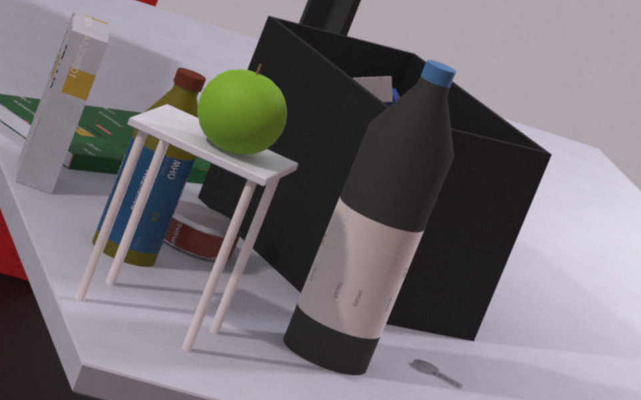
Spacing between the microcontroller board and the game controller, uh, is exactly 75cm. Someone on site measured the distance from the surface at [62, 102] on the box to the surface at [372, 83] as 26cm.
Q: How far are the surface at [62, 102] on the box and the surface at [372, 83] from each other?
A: 26cm
